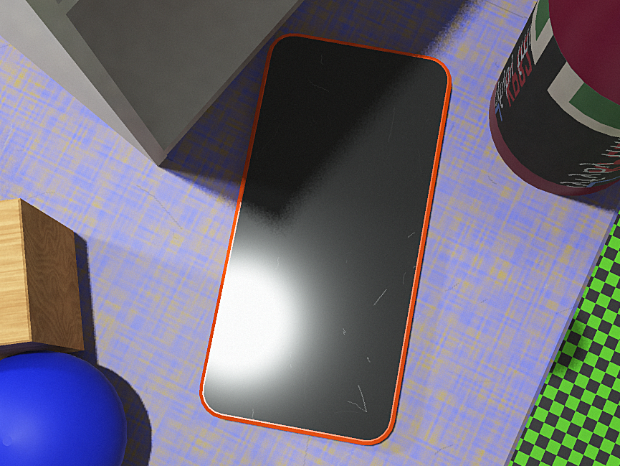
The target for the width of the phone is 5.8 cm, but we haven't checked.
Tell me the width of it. The phone has a width of 7.6 cm.
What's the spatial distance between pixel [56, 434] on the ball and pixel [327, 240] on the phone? Pixel [56, 434] on the ball and pixel [327, 240] on the phone are 12.4 cm apart.
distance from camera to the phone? Measured from the camera, the phone is 34.8 cm away.
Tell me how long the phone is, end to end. The longest visible dimension of the phone is 15.7 cm.
